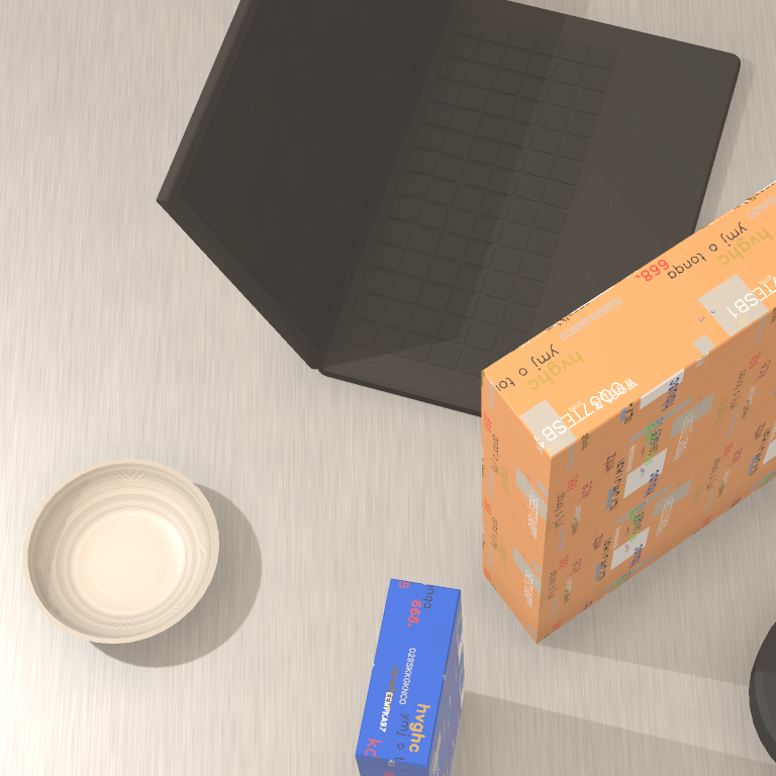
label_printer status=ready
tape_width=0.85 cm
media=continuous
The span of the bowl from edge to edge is 11.6 cm.
